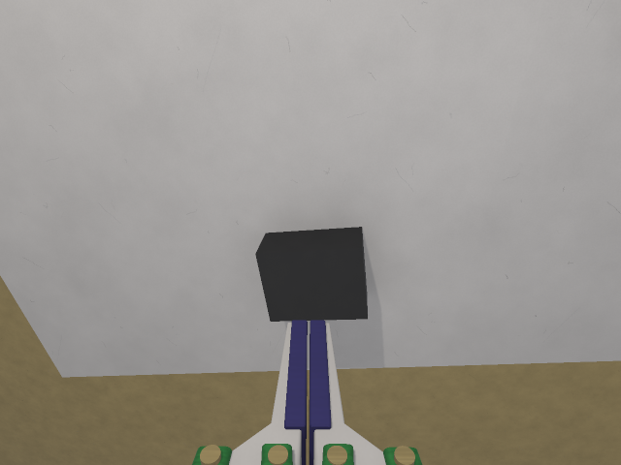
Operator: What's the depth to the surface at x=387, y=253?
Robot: approximately 269 millimeters
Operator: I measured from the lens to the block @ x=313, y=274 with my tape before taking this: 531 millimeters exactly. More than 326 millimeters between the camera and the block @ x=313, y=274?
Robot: yes
